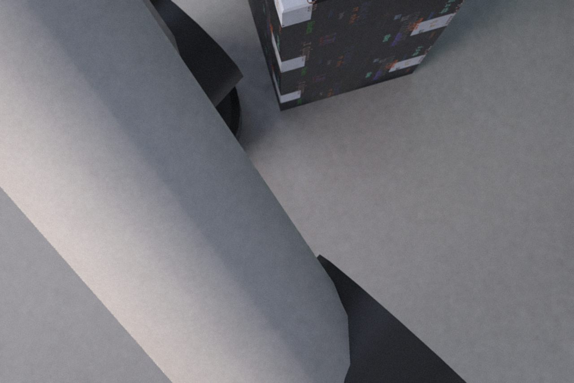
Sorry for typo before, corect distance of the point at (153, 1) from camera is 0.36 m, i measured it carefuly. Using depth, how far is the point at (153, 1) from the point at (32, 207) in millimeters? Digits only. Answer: 207
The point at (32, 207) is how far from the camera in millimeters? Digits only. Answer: 168
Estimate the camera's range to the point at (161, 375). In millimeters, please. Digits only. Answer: 472
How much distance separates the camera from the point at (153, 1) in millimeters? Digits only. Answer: 360
